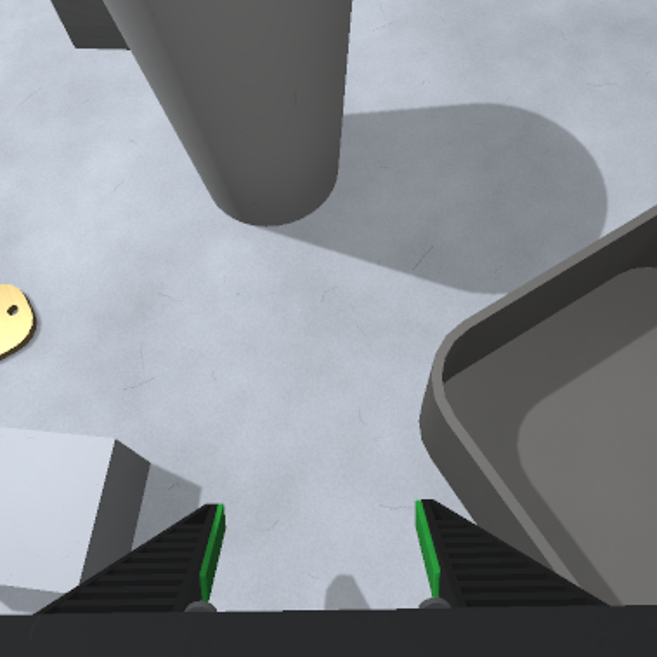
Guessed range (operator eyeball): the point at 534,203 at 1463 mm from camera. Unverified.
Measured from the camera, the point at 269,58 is 148 mm away.
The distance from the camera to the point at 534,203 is 220 mm.
